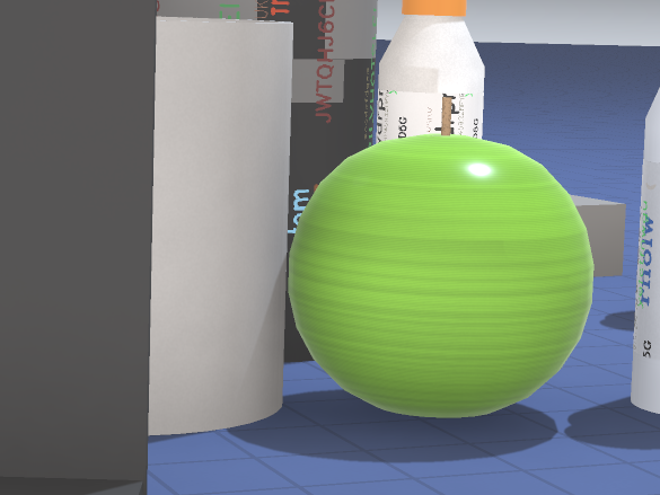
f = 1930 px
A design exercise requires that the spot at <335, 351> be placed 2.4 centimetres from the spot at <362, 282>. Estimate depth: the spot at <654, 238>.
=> 53.4 centimetres
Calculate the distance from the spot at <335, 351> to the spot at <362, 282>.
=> 2.3 centimetres
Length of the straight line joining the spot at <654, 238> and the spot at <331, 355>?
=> 9.9 centimetres
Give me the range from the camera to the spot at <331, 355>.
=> 50.4 centimetres
